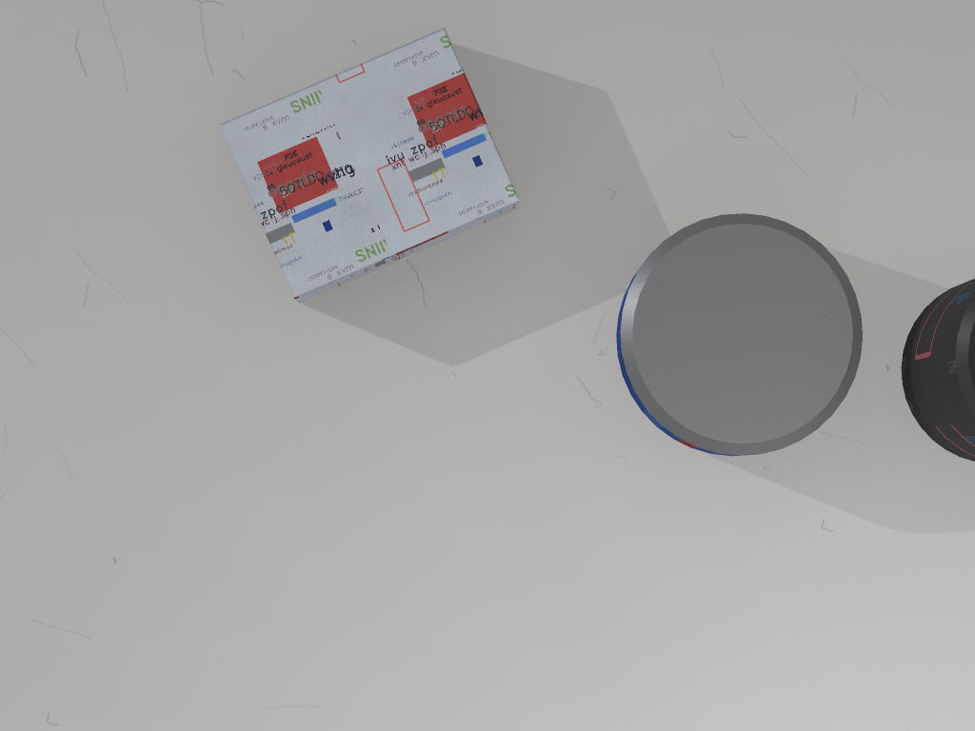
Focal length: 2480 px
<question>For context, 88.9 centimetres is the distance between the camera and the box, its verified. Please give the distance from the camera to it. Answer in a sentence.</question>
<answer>The distance between the lens and the box is 88.9 centimetres.</answer>
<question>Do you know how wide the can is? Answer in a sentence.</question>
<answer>Measured across, the can comes to 8.7 centimetres.</answer>
